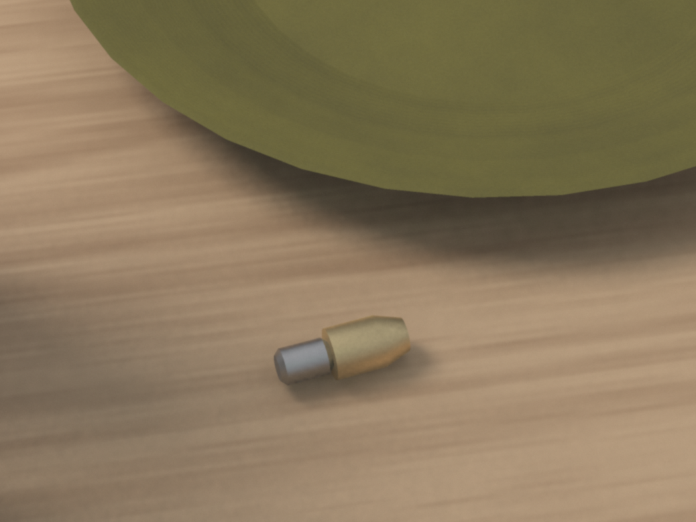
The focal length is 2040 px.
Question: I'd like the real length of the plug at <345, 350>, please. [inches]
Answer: 1.4

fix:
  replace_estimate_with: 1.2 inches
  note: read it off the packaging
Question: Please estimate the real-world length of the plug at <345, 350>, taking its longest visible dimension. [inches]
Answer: 1.2

